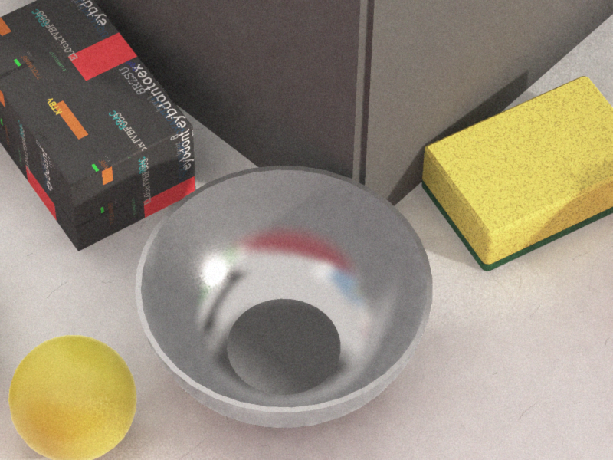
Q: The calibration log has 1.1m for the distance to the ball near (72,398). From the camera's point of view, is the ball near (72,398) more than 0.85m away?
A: yep
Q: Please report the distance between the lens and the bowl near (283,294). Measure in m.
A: The distance between the lens and the bowl near (283,294) is 1.2m.
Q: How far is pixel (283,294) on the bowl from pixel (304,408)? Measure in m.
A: The Euclidean distance from pixel (283,294) on the bowl to pixel (304,408) measures 0.11m.
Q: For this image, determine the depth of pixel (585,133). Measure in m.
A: Relative to the camera, pixel (585,133) sits at a depth of 1.22m.
